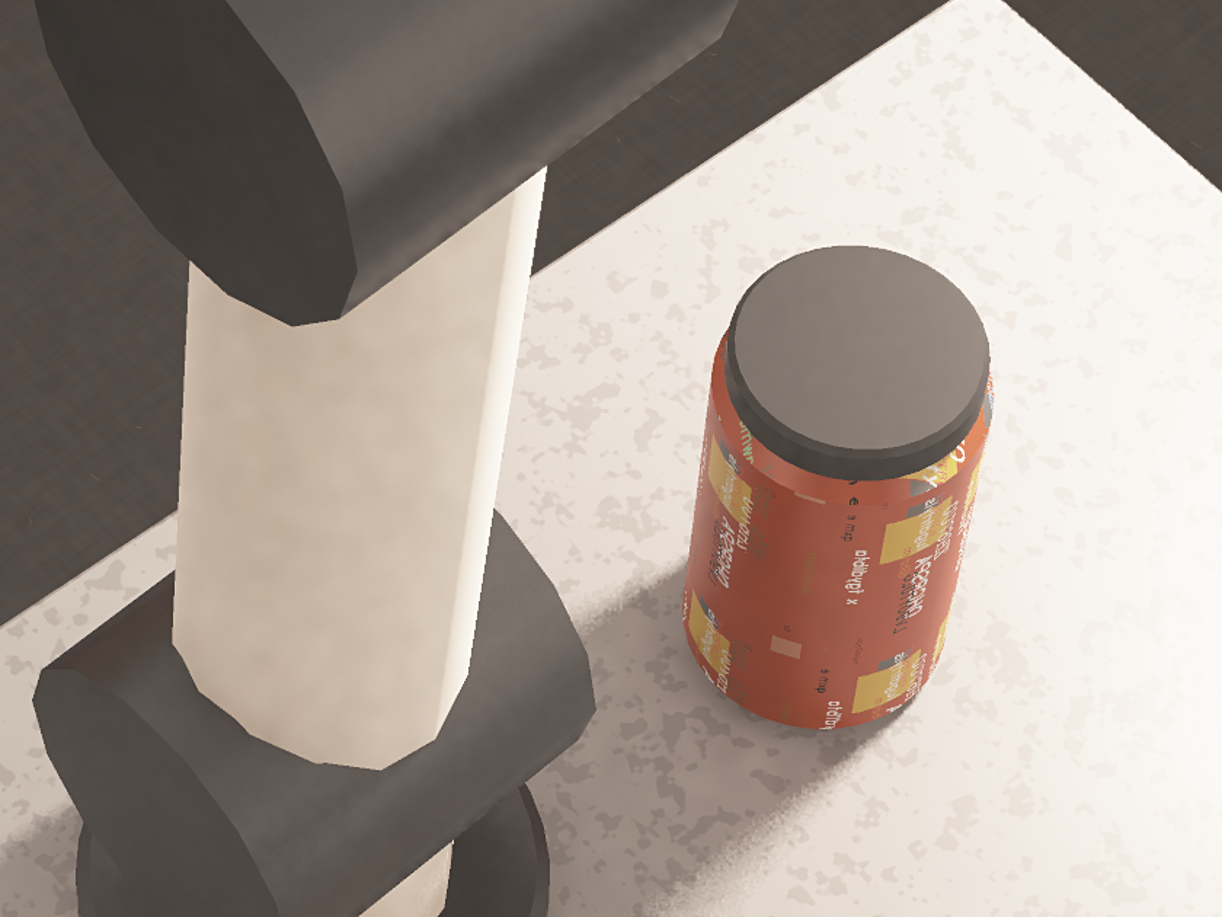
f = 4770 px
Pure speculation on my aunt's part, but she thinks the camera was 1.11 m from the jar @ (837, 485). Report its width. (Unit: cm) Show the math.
Depth ≈ 136.5 cm
Endpoints: (701, 467), (971, 506)
Size in pixels = √((971 - 701)² + (506 - 467)²) = 273 px
True size = depth · size in pixels / focal length = 136.5 · 273 / 4770 = 7.8 cm
